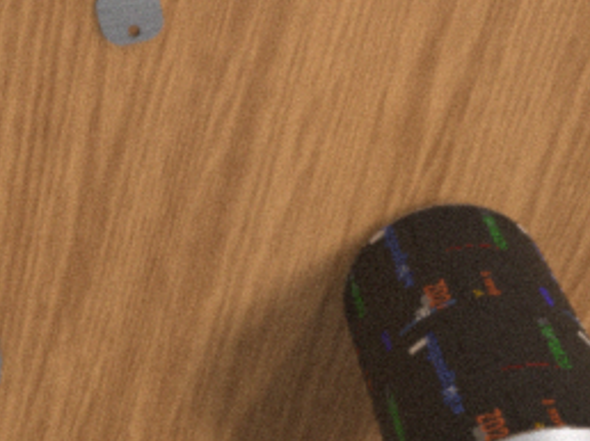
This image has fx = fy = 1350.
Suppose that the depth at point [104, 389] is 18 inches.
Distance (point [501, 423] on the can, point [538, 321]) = 1.8 inches
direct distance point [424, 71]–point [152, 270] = 4.2 inches
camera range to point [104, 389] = 18 inches
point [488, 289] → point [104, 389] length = 5.6 inches
